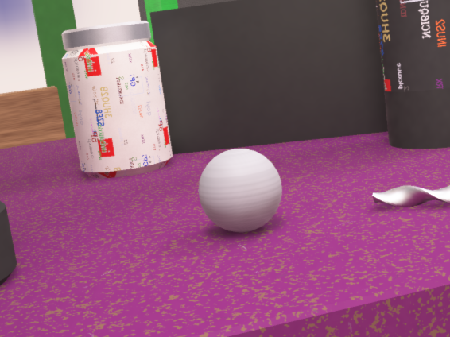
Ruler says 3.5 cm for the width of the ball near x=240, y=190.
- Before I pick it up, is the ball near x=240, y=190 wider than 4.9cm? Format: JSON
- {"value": false}
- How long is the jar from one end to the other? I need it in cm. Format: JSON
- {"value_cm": 10}
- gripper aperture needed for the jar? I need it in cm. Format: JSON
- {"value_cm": 6.4}
